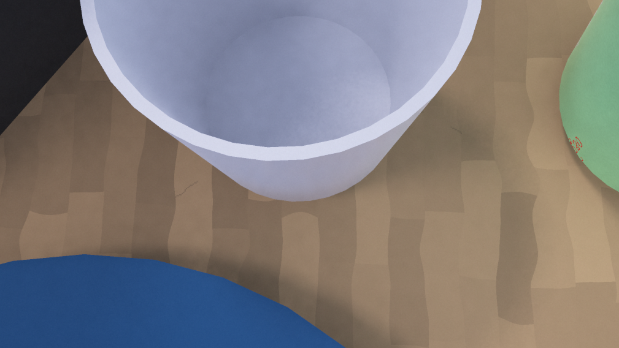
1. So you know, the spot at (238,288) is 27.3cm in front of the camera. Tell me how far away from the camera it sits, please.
27.3cm.
